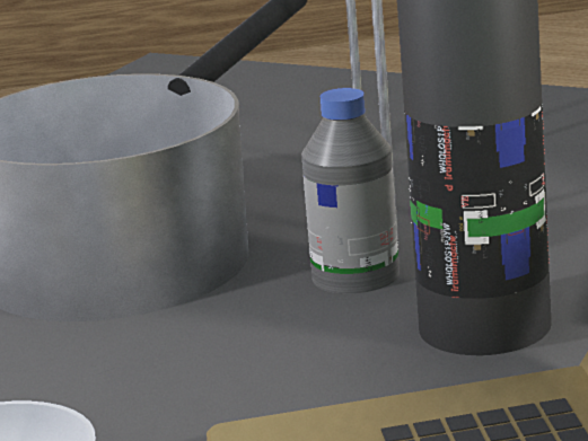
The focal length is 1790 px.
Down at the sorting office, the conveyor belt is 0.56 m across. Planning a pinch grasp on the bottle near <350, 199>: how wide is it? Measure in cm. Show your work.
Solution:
Depth ≈ 123.8 cm
Endpoints: (305, 194), (393, 187)
Size in pixels = √((393 − 305)² + (194 − 187)²) = 88 px
Real size = depth × size in pixels / focal length = 123.8 × 88 / 1790 = 6.1 cm
